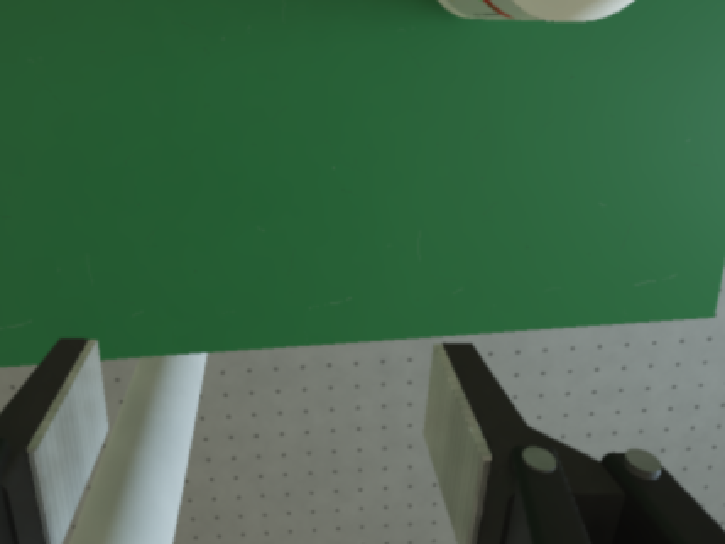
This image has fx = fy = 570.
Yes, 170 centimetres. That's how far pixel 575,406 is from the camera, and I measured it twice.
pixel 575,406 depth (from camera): 170 centimetres
